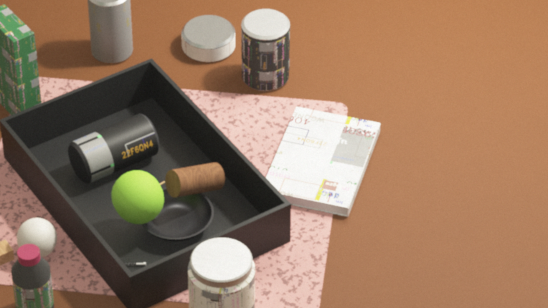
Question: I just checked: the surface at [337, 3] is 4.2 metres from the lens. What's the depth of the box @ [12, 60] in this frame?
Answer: Depth: 3.77 metres.

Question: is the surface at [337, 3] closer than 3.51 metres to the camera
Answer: No.

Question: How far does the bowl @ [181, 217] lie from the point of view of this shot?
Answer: It's 3.67 metres away.

